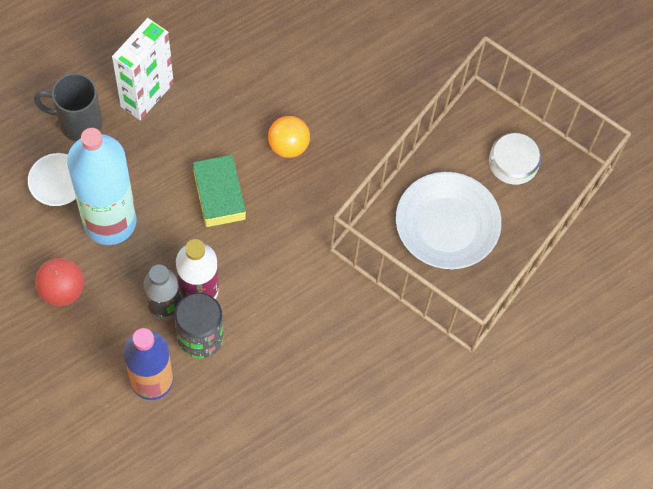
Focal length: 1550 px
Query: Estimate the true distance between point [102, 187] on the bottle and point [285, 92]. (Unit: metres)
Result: approx. 0.46 metres
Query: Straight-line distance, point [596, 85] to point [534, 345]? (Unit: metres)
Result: approx. 0.49 metres
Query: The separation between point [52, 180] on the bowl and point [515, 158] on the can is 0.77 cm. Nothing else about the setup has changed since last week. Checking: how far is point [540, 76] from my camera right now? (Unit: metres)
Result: approx. 2.54 metres
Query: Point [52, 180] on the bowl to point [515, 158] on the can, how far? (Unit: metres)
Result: 0.77 cm can't be right. It looks like about 0.77 metres.
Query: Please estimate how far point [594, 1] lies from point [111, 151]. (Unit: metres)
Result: approx. 0.96 metres
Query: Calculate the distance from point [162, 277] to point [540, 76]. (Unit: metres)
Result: approx. 0.7 metres
